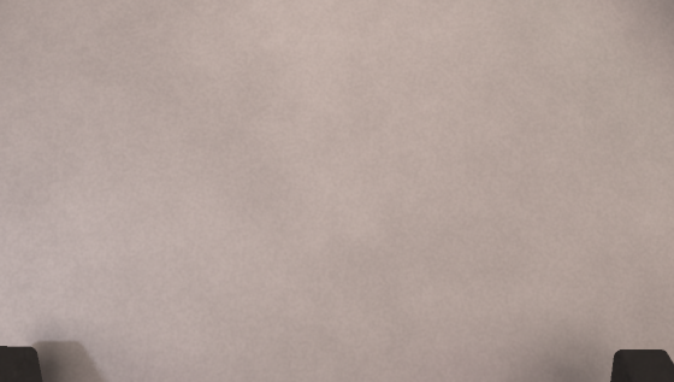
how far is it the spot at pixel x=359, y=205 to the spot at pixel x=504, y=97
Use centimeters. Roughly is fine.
Approximately 4cm.
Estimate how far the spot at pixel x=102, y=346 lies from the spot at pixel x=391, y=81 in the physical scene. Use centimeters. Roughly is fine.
That's roughly 8cm.
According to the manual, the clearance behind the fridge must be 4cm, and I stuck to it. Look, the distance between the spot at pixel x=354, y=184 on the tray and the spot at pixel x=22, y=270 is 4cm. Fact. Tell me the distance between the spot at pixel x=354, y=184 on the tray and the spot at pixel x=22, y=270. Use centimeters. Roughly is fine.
That's given as 4cm.
